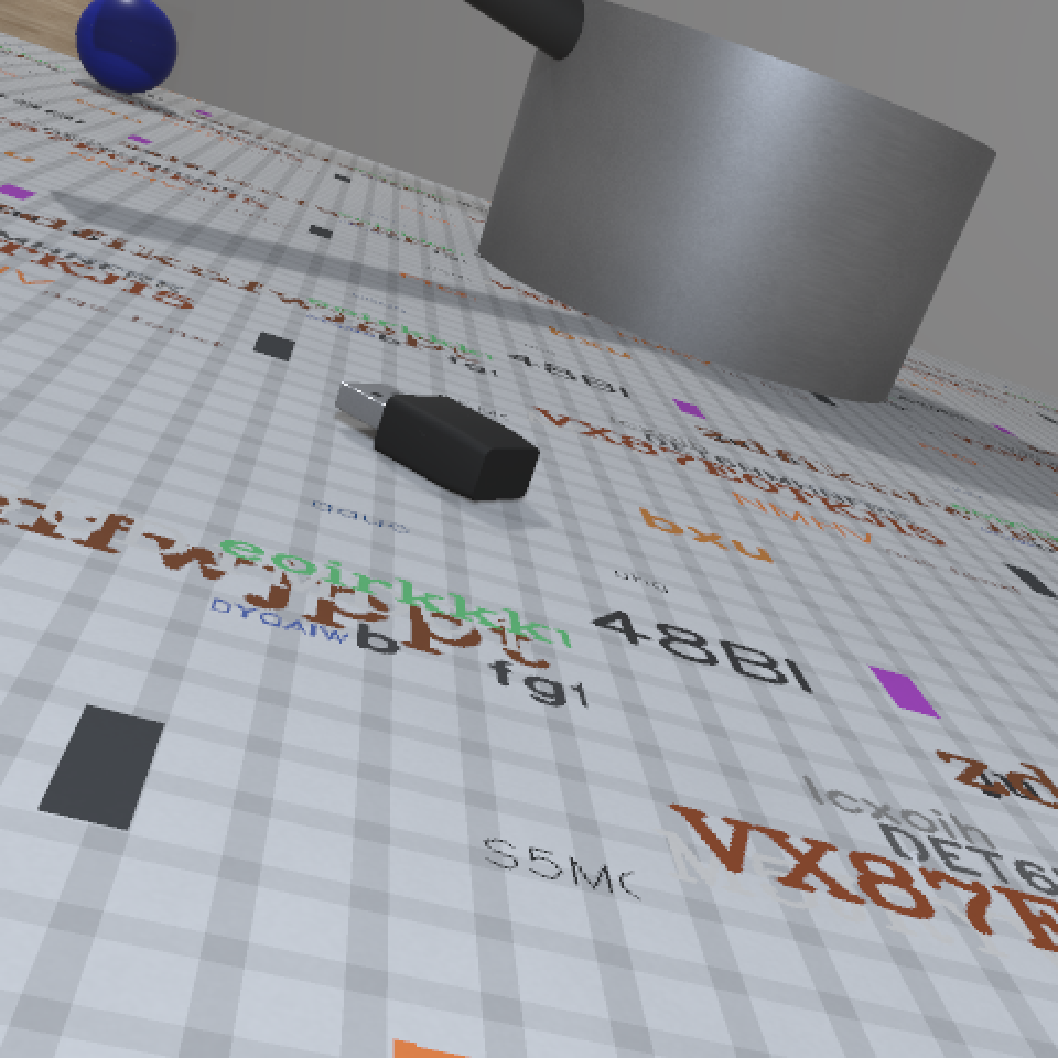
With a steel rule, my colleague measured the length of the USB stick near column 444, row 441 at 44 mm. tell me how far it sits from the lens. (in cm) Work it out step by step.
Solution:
Physical span ≈ 4.4 cm (from the question)
Edge pixels: (341, 390), (528, 484)
Apparent span = √((528 − 341)² + (484 − 390)²) = 209 px
Focal length ≈ 1440 px
Distance = focal length × physical span / apparent span = 1440 × 4.4 / 209 = 30.3 cm
